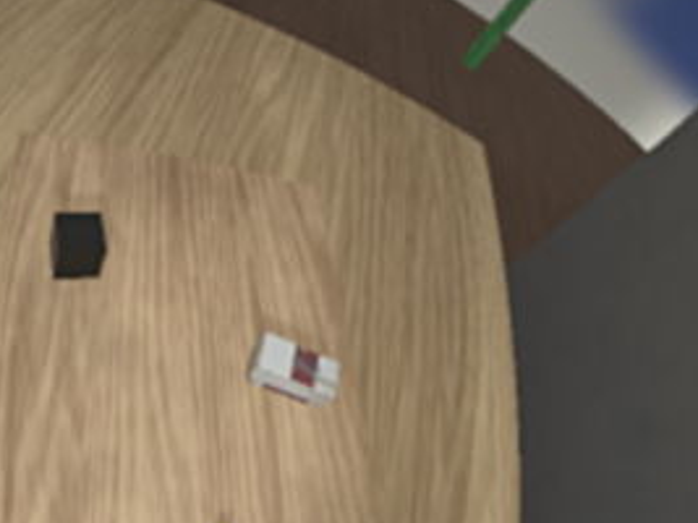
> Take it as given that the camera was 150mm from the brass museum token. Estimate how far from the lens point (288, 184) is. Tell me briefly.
Point (288, 184) has a depth from the camera of 559mm.
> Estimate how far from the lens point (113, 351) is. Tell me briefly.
The distance from the camera to point (113, 351) is 359mm.
